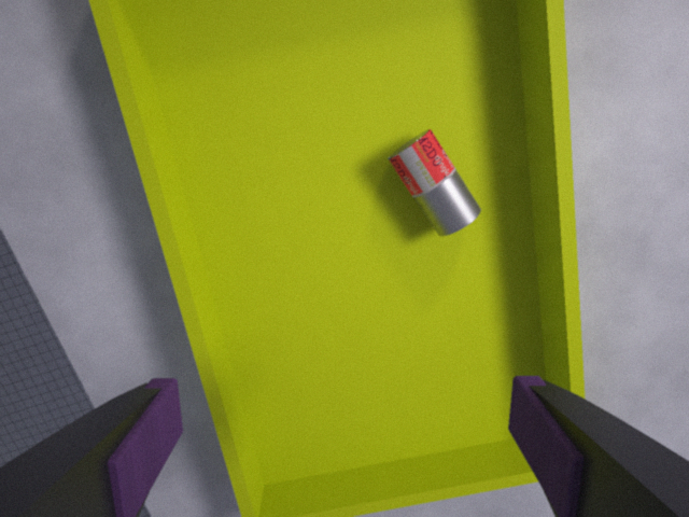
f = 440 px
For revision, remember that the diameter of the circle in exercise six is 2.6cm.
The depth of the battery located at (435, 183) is 21.9cm.
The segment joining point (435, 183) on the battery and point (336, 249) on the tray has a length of 6.7cm.
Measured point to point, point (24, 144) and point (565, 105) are 27.5cm apart.
